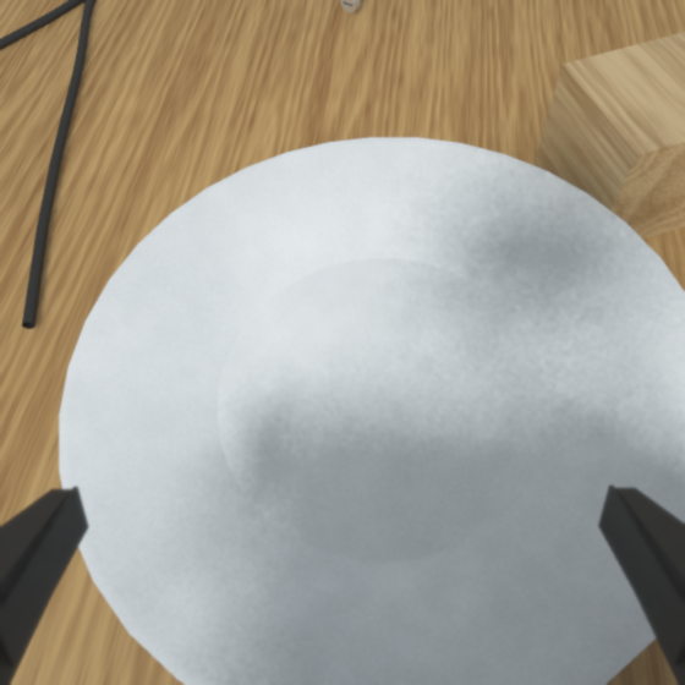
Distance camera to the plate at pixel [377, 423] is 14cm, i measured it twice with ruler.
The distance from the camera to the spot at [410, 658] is 11cm.
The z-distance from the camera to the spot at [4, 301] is 17cm.
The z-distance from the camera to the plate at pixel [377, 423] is 14cm.
